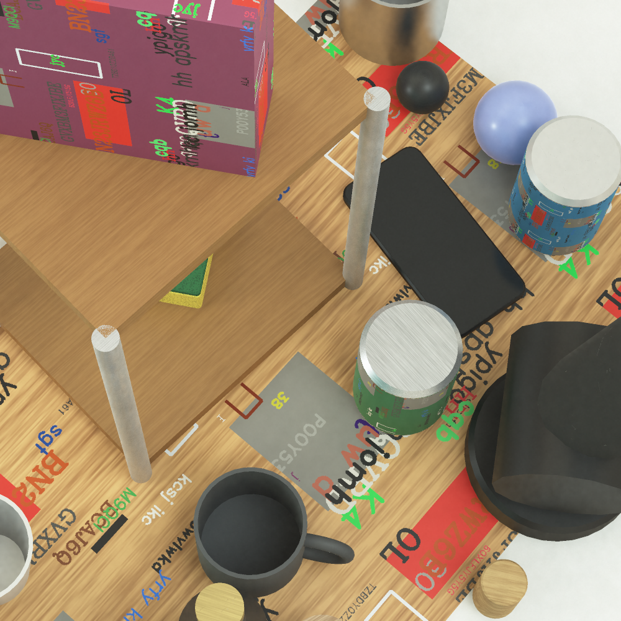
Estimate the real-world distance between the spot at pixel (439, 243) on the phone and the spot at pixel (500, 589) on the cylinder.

11.3 inches.

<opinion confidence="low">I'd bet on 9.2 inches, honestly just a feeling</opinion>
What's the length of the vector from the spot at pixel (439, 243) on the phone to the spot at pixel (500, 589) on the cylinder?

11.3 inches.

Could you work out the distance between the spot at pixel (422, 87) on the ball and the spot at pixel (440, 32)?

2.8 inches.

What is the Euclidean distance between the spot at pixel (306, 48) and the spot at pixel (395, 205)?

13 inches.

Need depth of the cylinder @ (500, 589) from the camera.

51 inches.

